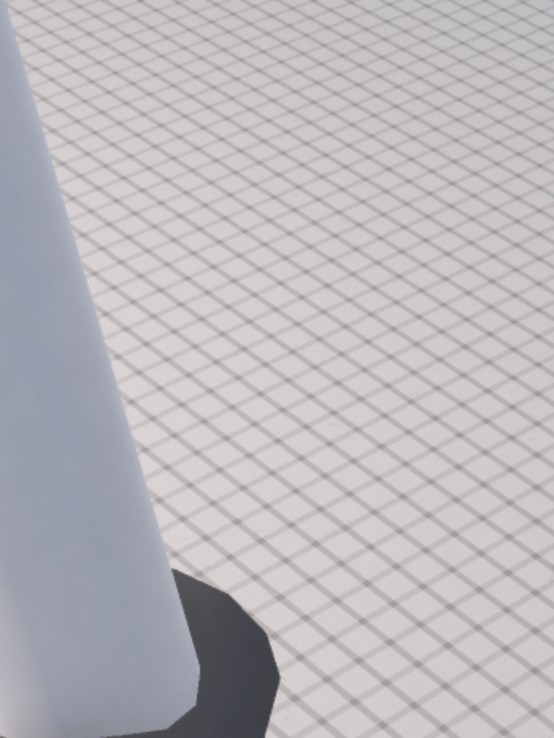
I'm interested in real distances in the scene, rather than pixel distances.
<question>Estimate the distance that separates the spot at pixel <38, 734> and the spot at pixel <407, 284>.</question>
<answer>about 20.9 inches</answer>
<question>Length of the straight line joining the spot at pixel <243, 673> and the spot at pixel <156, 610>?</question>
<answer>about 2.6 inches</answer>
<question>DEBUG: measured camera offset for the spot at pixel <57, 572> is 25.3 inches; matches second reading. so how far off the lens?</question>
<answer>25.3 inches</answer>
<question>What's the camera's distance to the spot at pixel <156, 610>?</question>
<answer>about 26.5 inches</answer>
